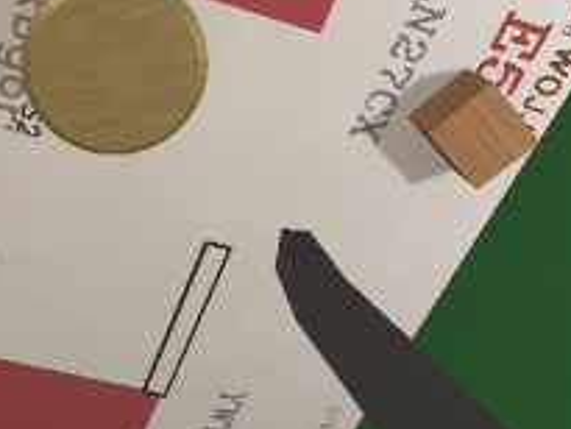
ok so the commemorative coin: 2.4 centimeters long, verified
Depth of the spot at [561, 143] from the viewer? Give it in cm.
74.8 centimetres

